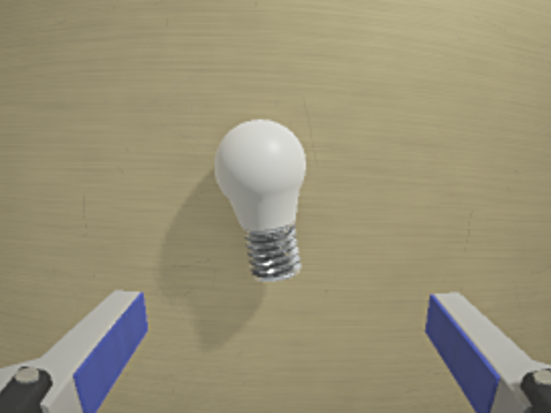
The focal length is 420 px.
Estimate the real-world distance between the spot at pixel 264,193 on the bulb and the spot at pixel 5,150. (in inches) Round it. 6 inches
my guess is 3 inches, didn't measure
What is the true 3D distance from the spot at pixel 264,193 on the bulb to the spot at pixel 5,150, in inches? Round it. 6 inches
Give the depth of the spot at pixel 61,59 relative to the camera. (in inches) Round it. 8 inches
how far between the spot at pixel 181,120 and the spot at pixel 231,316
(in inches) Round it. 4 inches
